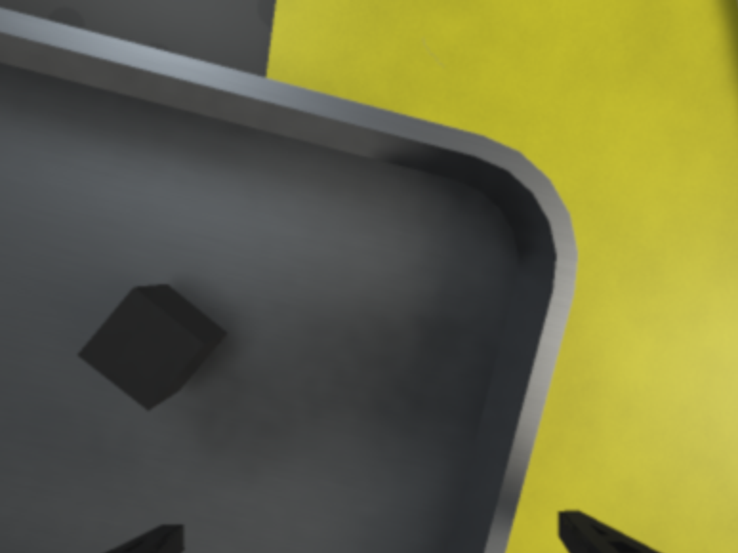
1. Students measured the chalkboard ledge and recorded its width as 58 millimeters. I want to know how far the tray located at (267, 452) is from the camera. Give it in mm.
177 millimeters.
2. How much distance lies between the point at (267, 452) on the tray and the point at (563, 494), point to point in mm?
96 millimeters.
